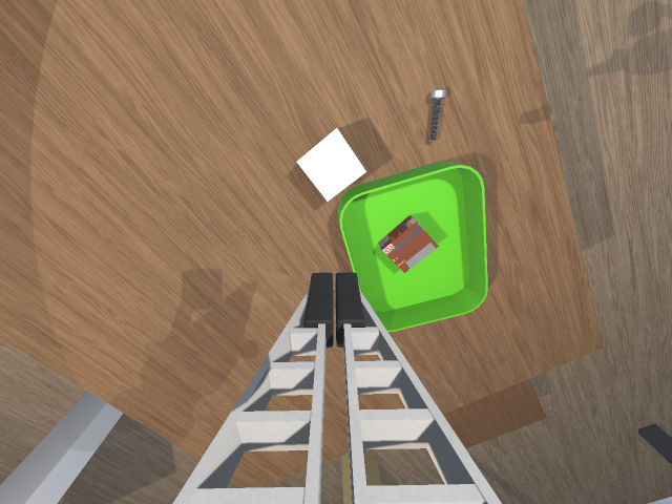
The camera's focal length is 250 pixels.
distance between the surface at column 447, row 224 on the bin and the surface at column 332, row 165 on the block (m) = 0.211
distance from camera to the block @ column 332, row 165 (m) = 0.296
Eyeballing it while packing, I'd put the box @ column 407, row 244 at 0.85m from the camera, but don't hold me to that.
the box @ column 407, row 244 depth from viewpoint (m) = 0.367
